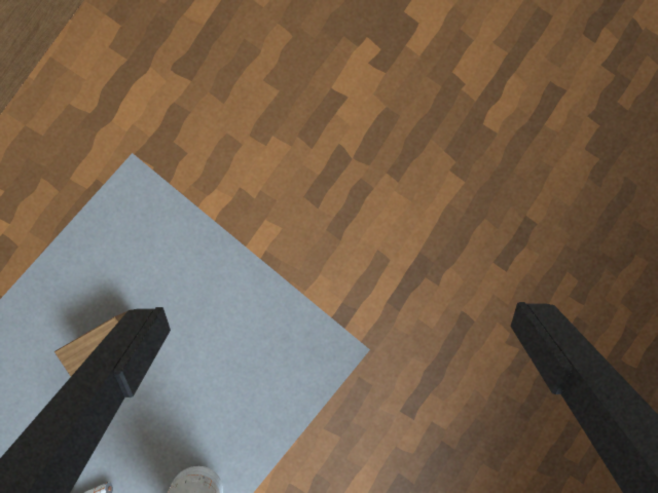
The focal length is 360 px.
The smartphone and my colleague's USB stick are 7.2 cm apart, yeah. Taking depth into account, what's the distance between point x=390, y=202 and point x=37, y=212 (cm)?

around 39 cm

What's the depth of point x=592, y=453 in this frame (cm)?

around 46.6 cm

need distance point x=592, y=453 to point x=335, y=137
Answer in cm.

around 52 cm

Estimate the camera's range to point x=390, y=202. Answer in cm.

around 43.1 cm

